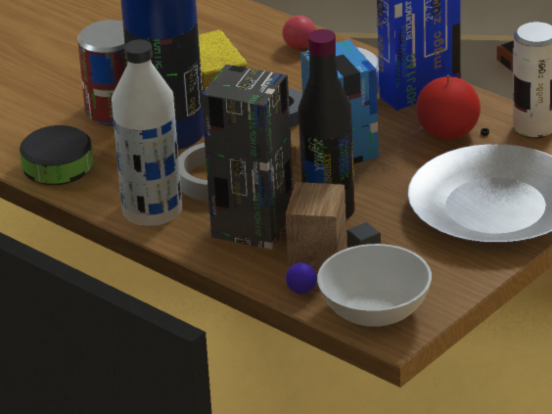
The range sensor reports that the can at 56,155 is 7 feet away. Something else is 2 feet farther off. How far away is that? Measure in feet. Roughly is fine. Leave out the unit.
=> 9
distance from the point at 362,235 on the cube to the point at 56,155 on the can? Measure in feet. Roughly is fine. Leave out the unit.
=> 1
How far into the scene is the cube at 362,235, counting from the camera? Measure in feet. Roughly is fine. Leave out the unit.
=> 7
